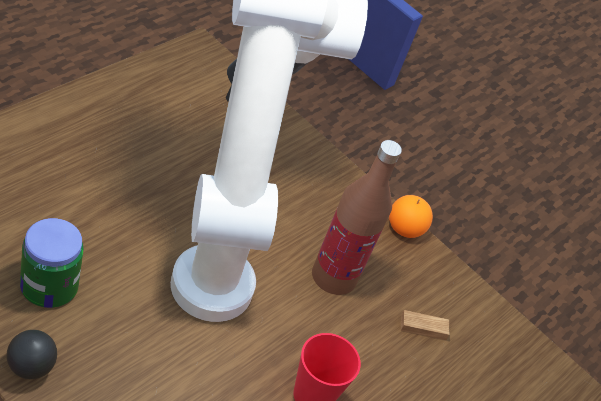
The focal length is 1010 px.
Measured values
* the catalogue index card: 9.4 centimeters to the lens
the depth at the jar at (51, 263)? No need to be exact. 138 centimeters
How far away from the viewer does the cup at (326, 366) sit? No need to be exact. 146 centimeters
